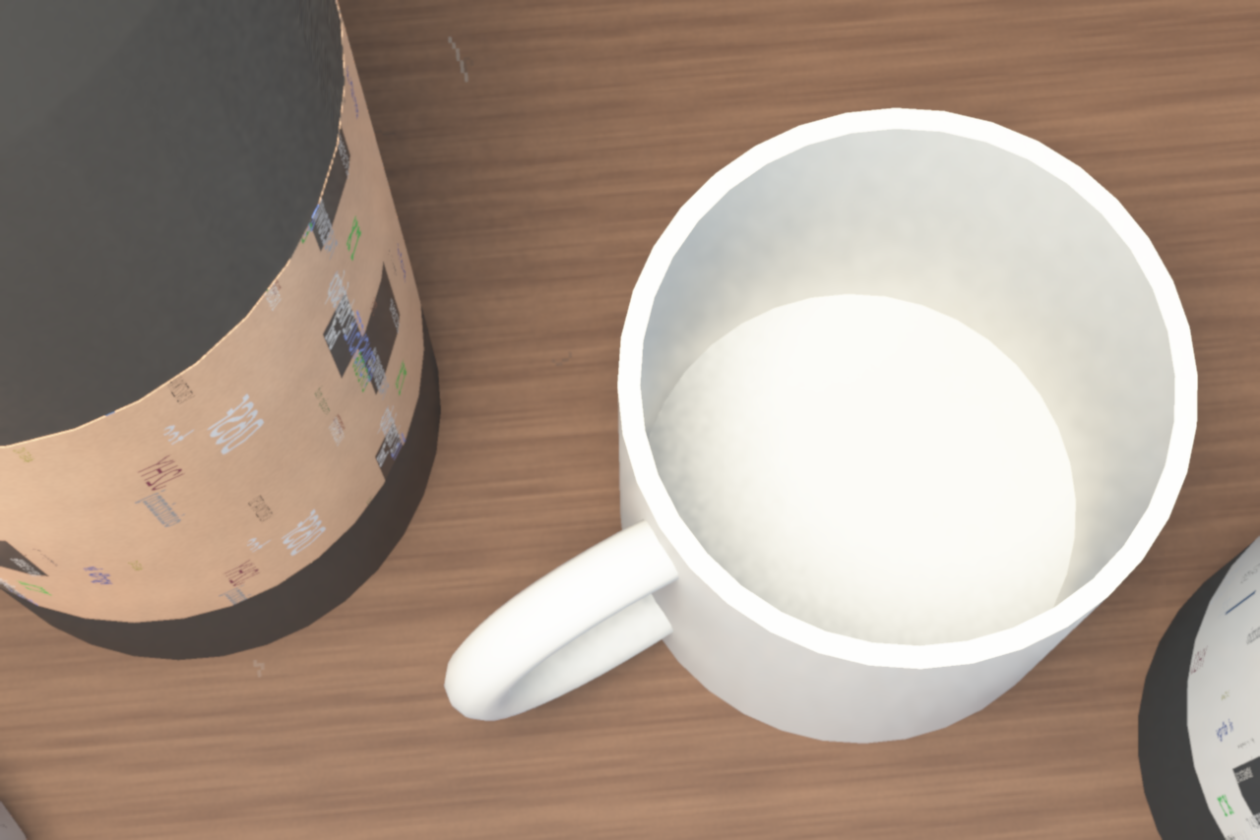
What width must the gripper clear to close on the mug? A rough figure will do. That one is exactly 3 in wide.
3 in
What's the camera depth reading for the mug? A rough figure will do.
18 in
